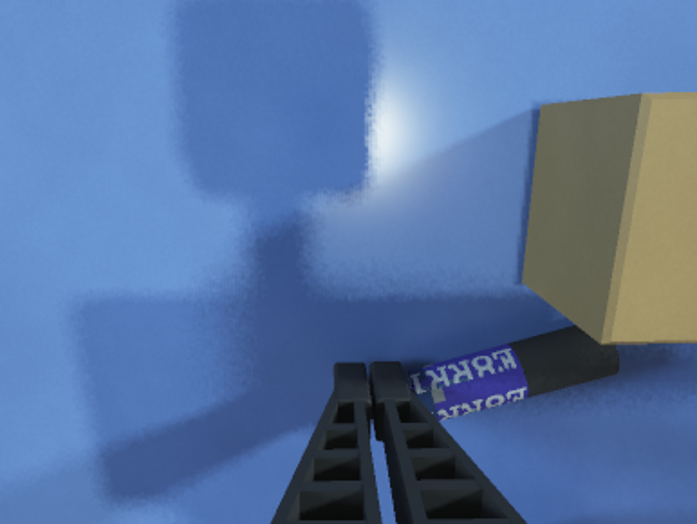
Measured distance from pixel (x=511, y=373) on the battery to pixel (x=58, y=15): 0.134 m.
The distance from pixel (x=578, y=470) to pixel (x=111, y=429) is 0.138 m.
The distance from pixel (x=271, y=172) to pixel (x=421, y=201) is 0.038 m.
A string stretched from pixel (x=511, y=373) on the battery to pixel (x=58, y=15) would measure 0.134 m.
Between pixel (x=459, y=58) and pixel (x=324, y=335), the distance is 0.076 m.
